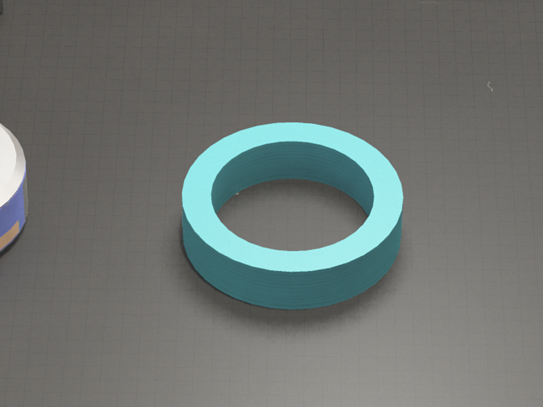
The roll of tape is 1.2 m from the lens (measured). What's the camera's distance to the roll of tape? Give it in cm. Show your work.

Distance from the camera = 120.0 cm (your figure)
No estimate is needed, so the answer is 120.0 cm.
